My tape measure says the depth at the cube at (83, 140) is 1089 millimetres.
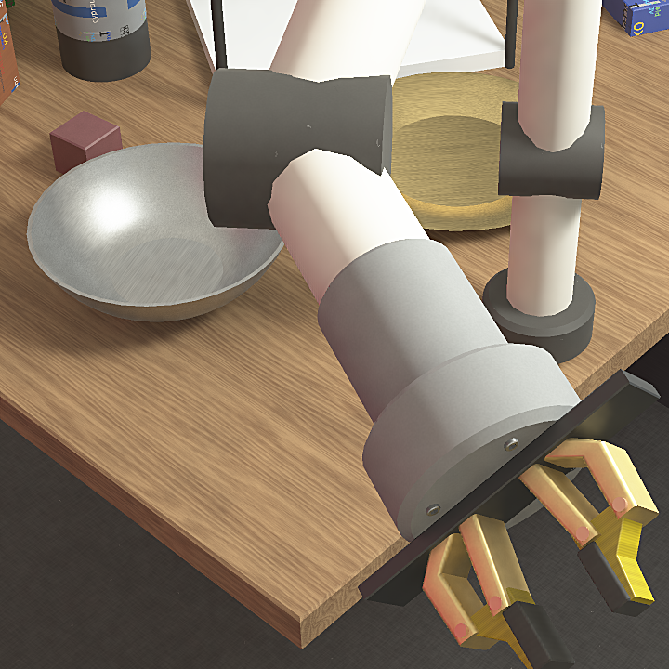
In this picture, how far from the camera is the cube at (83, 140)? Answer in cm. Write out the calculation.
Distance ~ 108.9 cm (from the question)
There's nothing to calculate: the depth is 108.9 cm.
